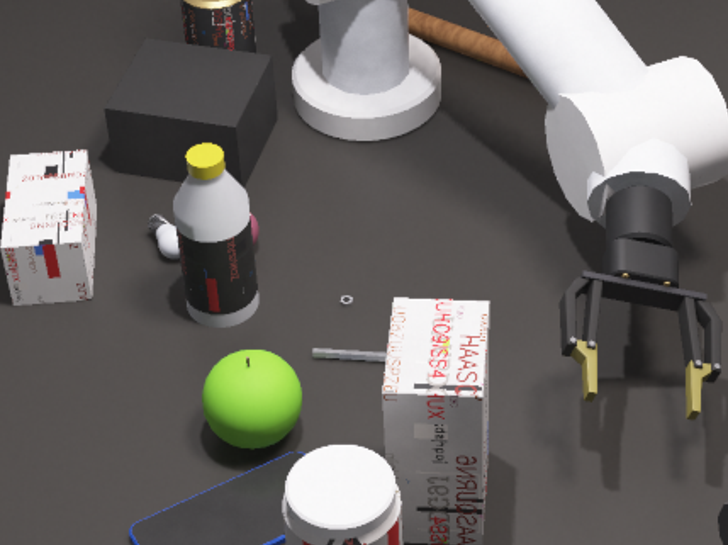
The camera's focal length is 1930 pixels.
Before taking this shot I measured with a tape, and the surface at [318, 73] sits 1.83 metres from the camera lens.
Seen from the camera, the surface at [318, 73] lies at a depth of 1.83 metres.
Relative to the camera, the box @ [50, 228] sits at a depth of 1.63 metres.
